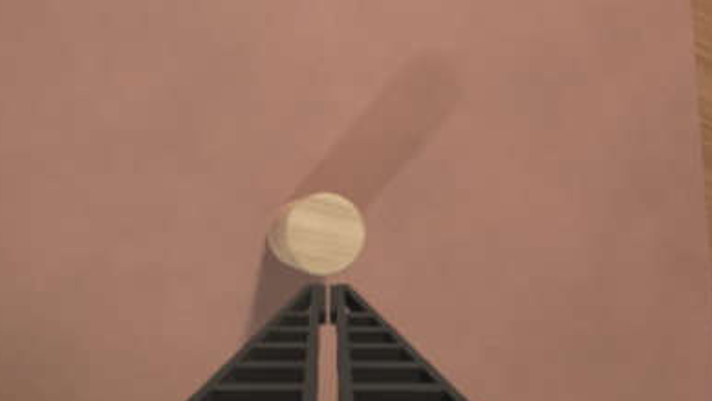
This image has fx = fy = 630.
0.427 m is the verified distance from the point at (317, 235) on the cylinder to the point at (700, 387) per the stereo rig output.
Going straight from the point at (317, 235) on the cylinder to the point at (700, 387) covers 0.427 m.
